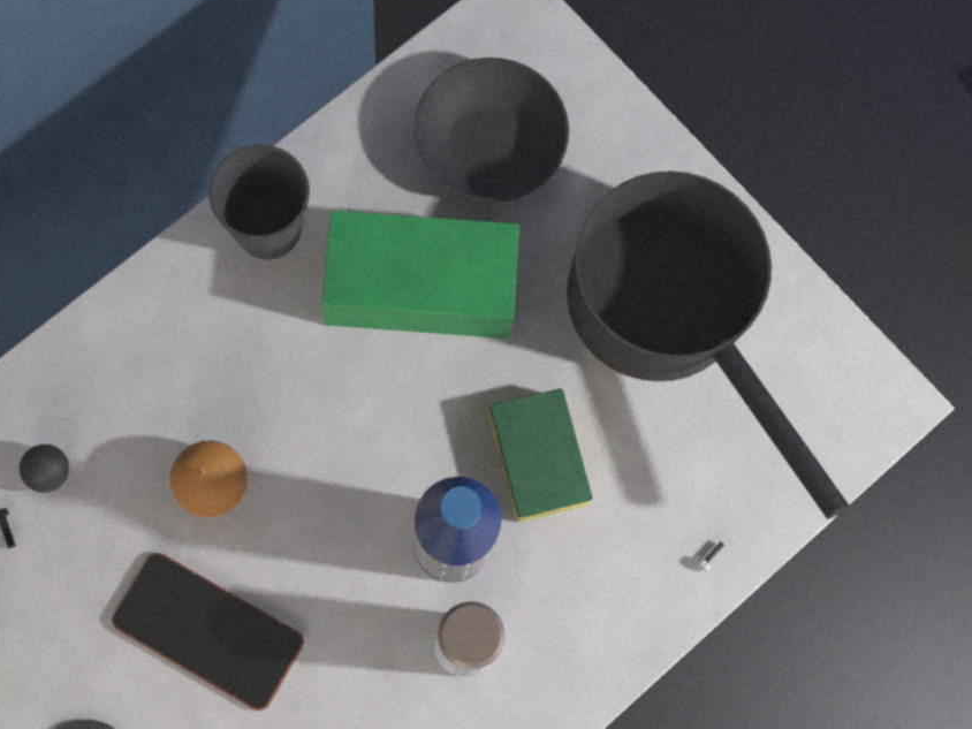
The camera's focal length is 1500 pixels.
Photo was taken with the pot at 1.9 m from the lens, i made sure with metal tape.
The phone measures 0.1 m across.
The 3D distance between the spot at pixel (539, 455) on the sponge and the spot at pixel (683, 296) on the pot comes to 0.29 m.
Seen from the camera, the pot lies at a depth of 1.9 m.
